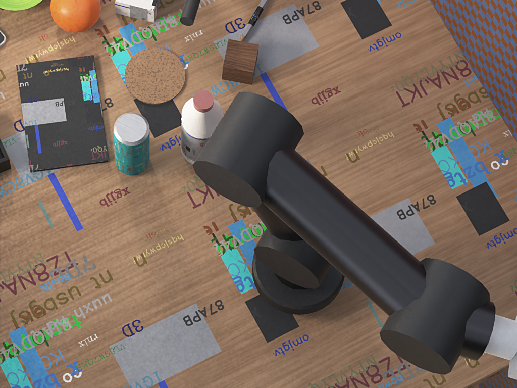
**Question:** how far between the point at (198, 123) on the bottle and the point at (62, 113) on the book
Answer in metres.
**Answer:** 0.26

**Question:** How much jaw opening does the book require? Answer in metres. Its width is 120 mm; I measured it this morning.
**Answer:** 0.12

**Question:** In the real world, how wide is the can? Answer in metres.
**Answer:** 0.05

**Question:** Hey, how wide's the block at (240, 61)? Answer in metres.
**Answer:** 0.05

